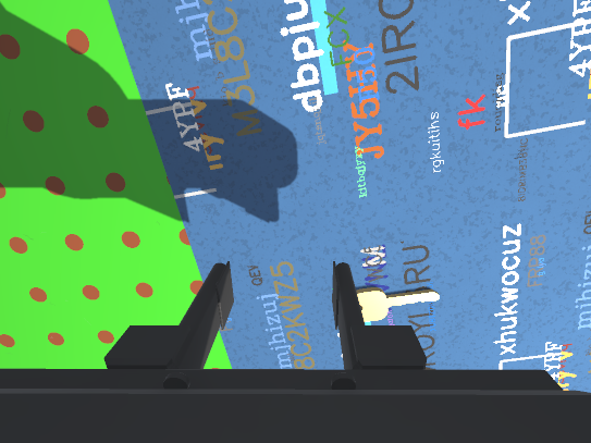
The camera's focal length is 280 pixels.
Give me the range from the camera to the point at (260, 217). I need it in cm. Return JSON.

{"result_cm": 14.6}

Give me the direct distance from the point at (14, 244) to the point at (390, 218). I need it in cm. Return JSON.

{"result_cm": 20.1}

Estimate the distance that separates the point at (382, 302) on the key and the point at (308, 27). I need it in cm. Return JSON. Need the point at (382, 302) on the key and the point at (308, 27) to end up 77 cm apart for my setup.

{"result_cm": 13.8}

